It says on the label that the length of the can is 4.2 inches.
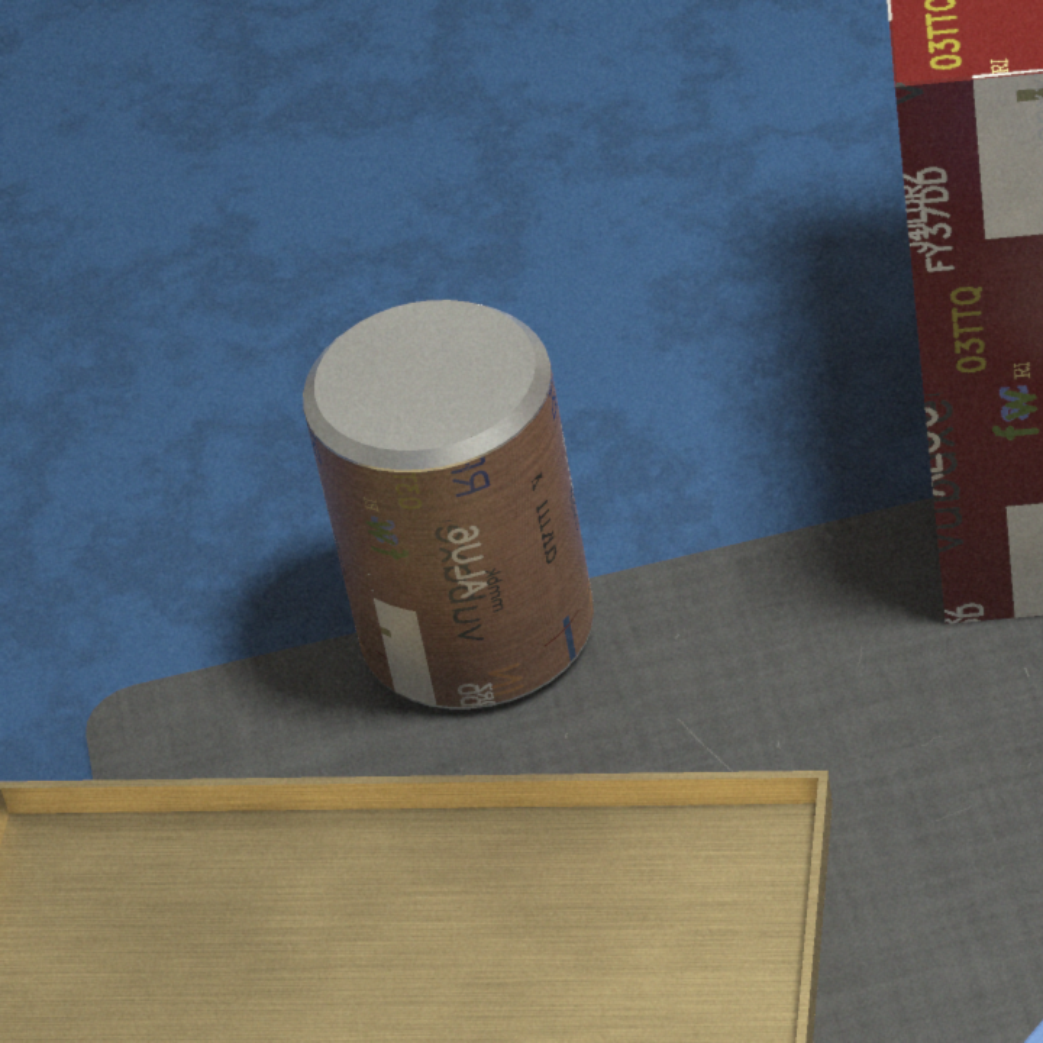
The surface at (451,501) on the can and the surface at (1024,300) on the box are 5.9 inches apart.
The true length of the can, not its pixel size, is 4.2 inches.
